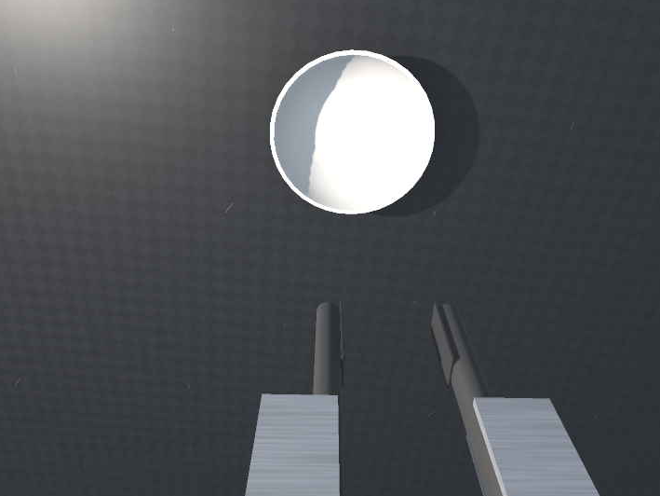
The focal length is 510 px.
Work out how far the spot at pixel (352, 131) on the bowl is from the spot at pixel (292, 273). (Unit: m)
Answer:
0.143 meters
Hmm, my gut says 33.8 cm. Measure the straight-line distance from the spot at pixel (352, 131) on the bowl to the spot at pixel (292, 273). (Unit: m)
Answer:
0.143 meters
